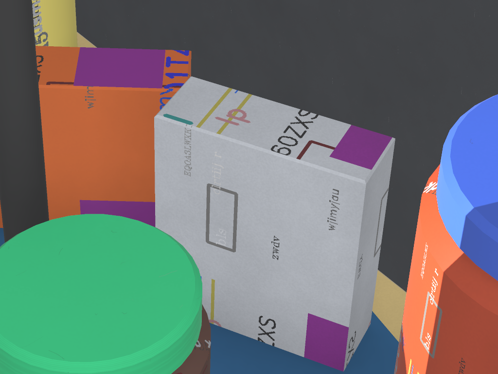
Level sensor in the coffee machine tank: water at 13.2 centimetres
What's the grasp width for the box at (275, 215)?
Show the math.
Depth: about 46.4 cm
Edge pixels: (155, 189), (379, 257)
Size in the image = sqrt((379 - 155)^2 + (257 - 189)^2) = 234 px
Focal length: about 1330 px
Real size = depth * size in the image / focal length = 46.4 * 234 / 1330 = 8.2 cm
